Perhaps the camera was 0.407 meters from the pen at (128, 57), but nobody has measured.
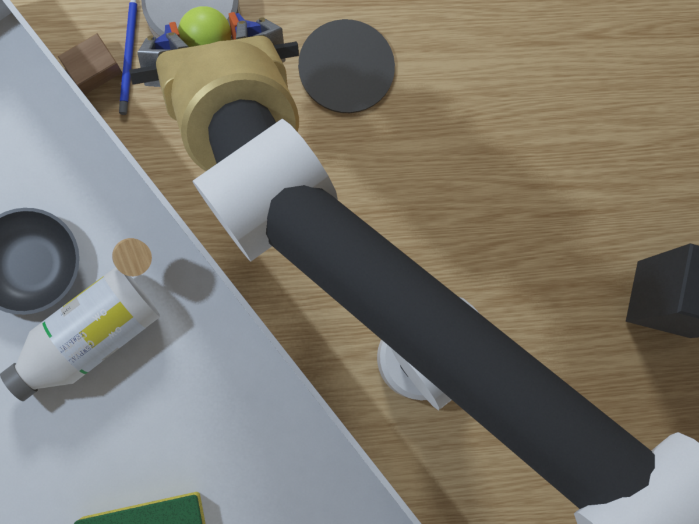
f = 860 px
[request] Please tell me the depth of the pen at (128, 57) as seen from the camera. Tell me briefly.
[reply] About 0.771 meters.
